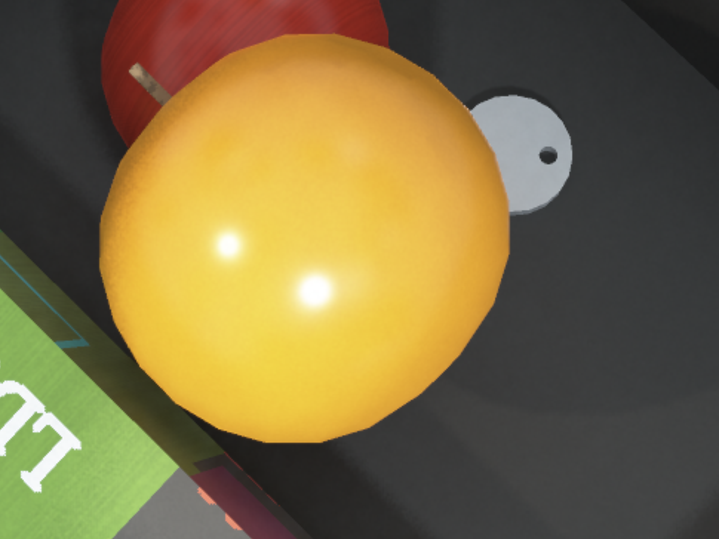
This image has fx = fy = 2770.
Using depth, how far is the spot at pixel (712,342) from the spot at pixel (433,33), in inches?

3.6

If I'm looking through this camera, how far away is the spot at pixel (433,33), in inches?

24

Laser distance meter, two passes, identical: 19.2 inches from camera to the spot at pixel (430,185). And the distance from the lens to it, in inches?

19.2

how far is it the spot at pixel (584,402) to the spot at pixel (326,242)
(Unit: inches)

5.1

